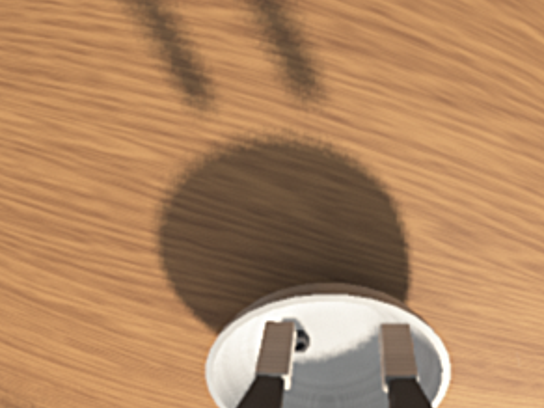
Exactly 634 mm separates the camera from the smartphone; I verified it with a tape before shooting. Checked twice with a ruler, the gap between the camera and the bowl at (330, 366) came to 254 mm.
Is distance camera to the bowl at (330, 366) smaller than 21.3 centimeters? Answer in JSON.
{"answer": false}
